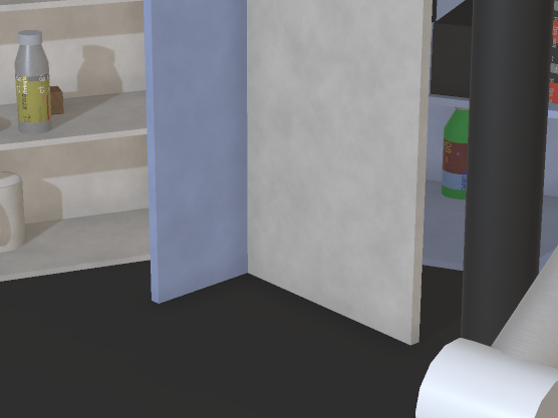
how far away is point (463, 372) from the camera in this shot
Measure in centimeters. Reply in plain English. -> Close to 80.5 cm.
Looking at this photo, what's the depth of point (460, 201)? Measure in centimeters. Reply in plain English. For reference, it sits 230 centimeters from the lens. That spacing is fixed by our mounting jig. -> According to the information above, 230 cm.
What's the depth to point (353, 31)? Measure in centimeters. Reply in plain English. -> 180.3 cm from the camera.
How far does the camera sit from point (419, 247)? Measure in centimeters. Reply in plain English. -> Depth: 180.9 cm.
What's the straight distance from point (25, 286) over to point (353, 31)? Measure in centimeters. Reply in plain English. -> Straight line: 54.7 cm.
